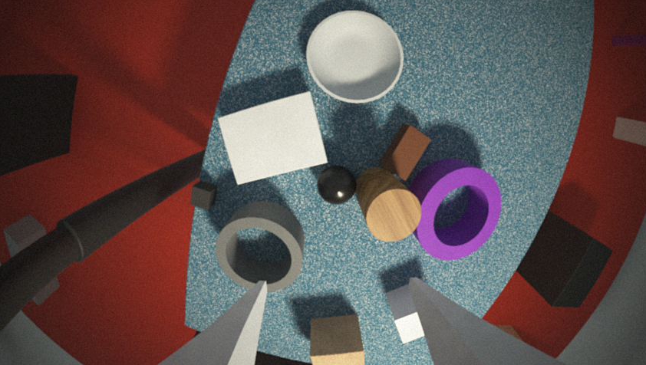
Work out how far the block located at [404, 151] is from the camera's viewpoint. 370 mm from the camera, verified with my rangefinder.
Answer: You said it's 370 mm.
